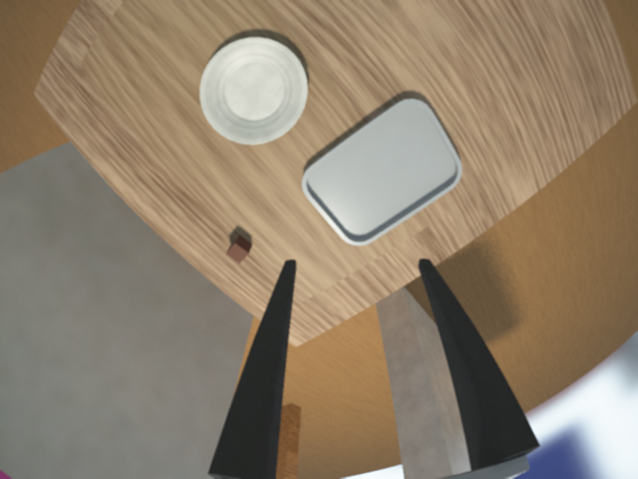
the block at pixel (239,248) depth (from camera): 0.43 m
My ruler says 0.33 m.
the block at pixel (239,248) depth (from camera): 0.33 m
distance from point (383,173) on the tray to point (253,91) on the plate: 0.16 m
